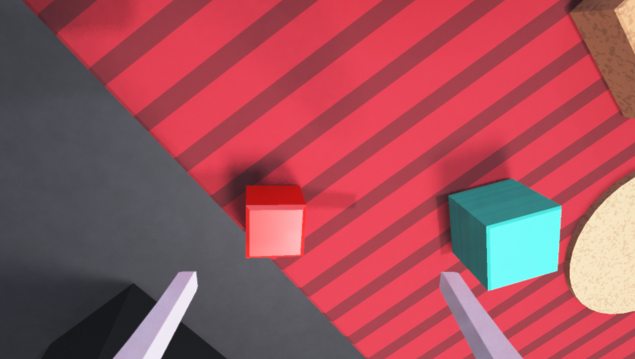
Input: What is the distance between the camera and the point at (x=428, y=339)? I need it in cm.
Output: Maybe 21.6 centimetres.
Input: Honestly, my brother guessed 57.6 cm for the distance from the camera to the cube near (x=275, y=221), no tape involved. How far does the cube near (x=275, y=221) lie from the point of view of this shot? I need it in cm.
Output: It's roughly 14.6 centimetres from the lens.
